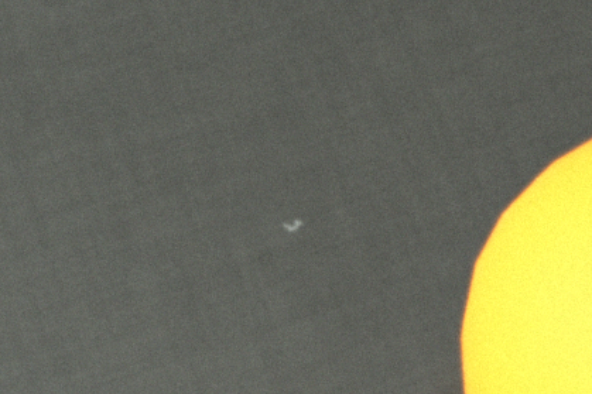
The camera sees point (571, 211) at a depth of 15.9 in.
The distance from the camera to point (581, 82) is 19.2 in.
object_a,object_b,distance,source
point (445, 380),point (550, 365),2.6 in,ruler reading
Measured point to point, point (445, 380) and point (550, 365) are 2.6 in apart.
